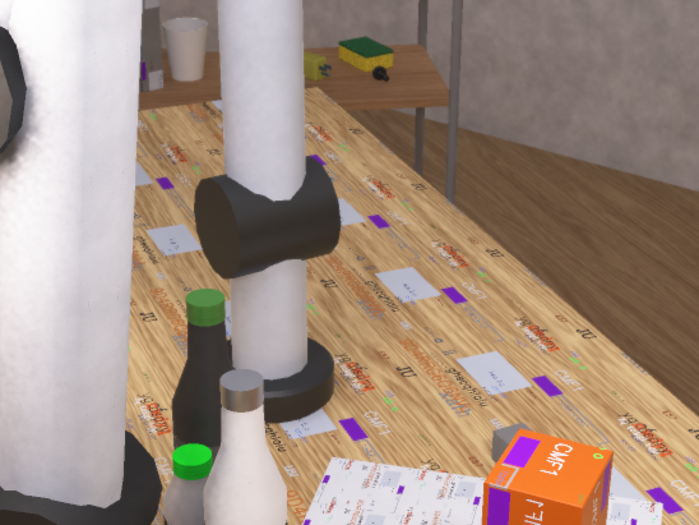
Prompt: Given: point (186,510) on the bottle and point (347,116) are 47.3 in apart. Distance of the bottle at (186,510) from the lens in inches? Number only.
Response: 49.5

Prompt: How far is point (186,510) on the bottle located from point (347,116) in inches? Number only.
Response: 47.3

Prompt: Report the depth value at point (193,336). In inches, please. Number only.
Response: 50.1

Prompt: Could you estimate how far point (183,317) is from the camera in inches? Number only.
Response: 69.8

